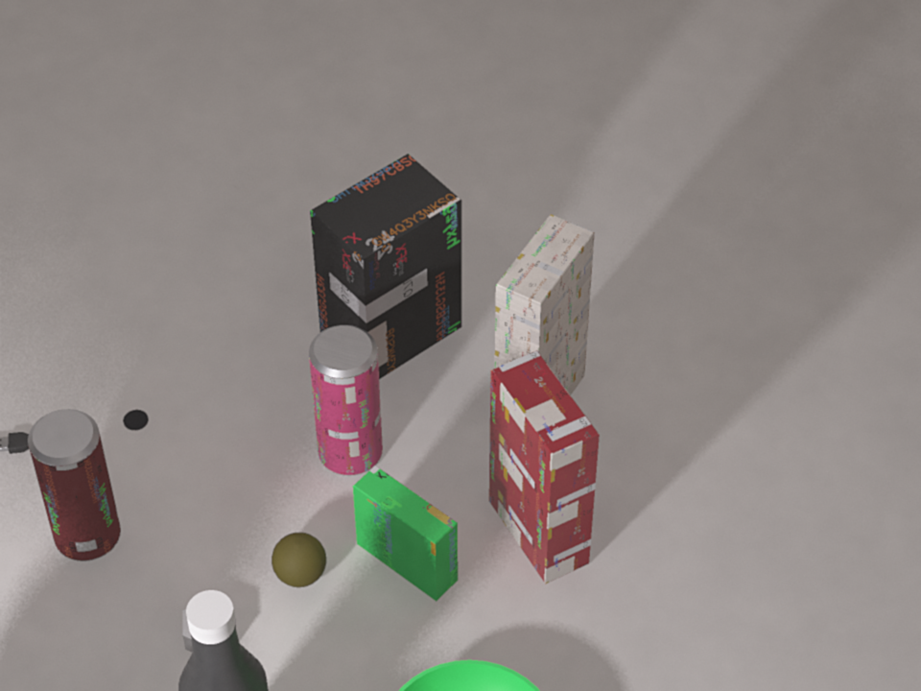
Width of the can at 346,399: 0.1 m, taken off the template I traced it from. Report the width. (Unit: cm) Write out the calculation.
Physical span ≈ 10.0 cm, as given
So the width is 10.0 cm.
